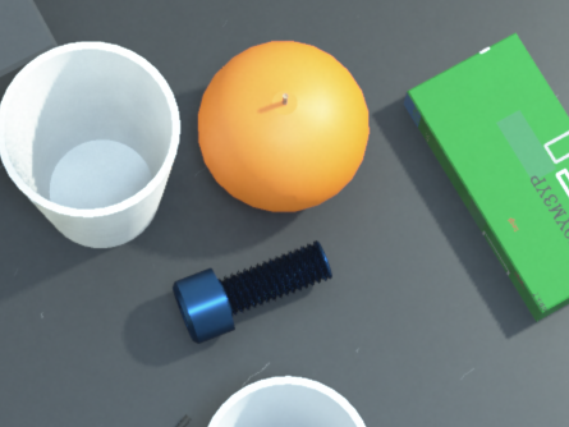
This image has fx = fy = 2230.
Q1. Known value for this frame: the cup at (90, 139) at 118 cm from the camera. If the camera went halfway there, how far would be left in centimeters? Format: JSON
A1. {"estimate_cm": 59}

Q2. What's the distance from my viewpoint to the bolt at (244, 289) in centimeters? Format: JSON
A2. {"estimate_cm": 114}

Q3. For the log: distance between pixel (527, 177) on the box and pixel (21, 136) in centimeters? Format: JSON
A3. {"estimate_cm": 26}

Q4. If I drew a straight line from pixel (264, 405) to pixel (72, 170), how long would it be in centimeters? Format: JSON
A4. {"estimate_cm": 18}

